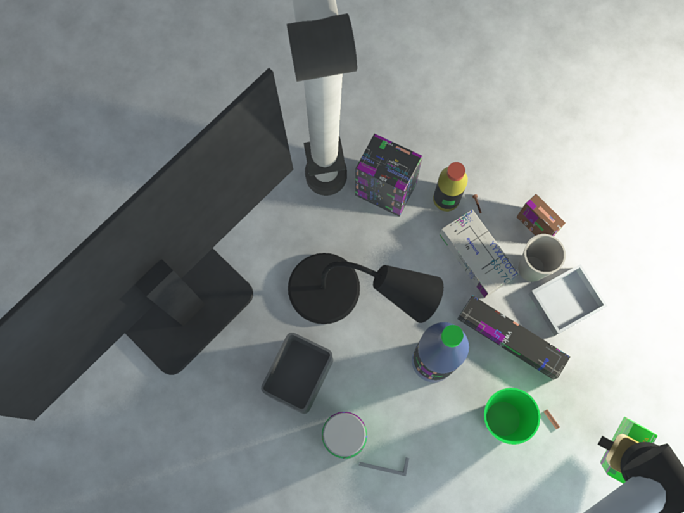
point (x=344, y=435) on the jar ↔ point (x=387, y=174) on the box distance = 43.7 cm
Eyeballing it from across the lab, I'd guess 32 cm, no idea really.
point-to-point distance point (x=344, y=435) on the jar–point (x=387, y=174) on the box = 43.7 cm
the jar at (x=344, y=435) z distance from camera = 128 cm
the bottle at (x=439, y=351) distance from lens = 122.7 cm
